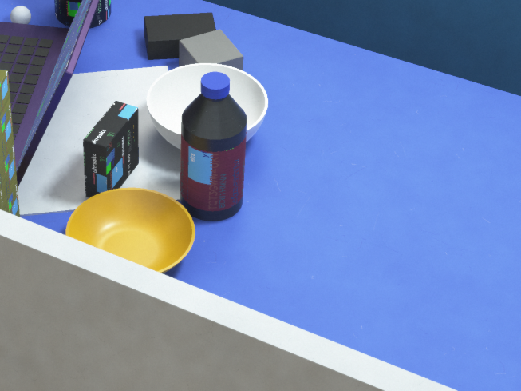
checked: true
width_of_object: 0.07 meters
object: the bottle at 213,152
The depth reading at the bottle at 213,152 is 1.51 meters.
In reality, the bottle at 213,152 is 0.07 meters wide.
